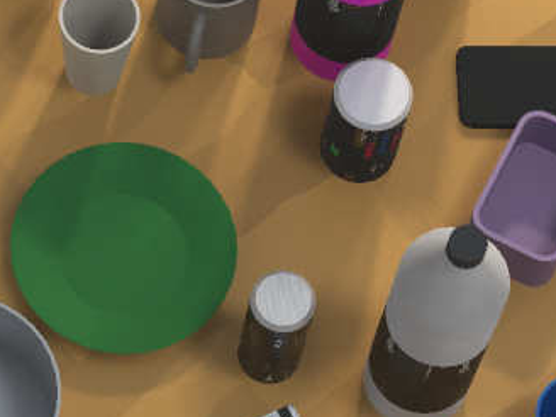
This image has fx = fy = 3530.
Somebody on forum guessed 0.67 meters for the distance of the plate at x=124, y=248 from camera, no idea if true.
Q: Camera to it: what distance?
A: About 2.97 meters.
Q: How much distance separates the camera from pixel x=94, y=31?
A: Estimated at 3.01 meters.
